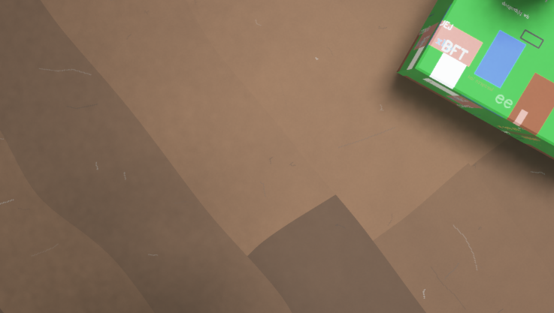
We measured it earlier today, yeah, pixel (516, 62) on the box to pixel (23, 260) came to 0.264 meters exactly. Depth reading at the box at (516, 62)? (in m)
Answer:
0.228 meters
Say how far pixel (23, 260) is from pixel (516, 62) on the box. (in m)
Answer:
0.264 meters
